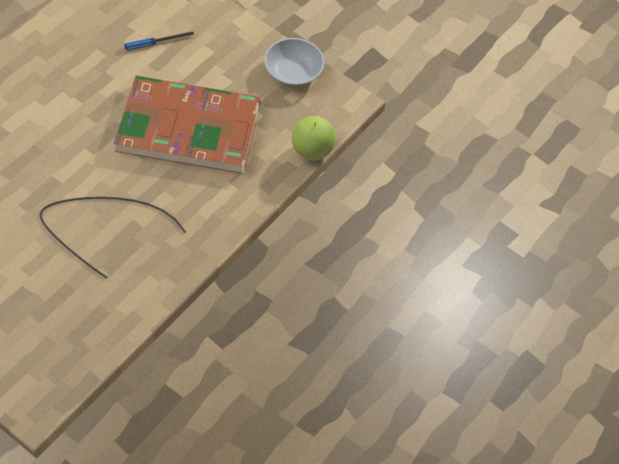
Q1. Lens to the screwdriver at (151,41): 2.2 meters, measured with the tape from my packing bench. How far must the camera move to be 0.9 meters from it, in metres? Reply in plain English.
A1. It works out to 1.3 meters.

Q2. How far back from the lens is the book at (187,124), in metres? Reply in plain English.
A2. The camera is 2.08 meters from the book at (187,124).

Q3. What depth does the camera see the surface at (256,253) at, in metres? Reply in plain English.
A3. It's 2.96 meters away.

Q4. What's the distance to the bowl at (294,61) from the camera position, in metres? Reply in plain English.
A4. The camera is 2.2 meters from the bowl at (294,61).

